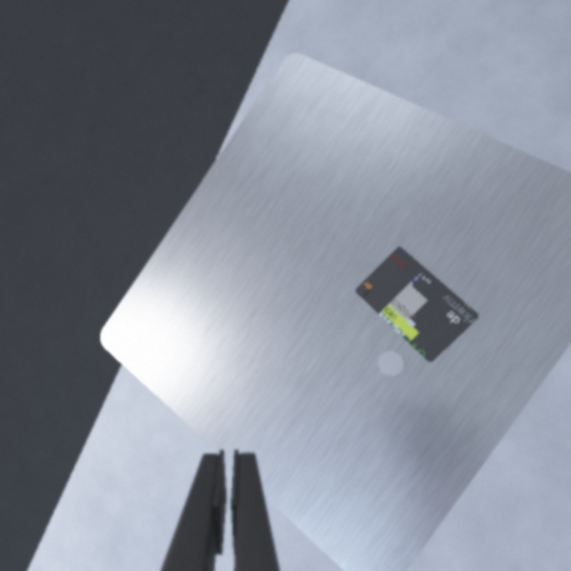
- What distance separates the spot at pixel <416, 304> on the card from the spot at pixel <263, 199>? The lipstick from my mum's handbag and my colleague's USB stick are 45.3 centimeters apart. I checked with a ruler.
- about 17.3 centimeters
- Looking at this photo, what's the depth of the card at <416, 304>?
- about 39.2 centimeters
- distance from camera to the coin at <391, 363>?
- about 38.8 centimeters
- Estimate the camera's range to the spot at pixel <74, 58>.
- about 173 centimeters
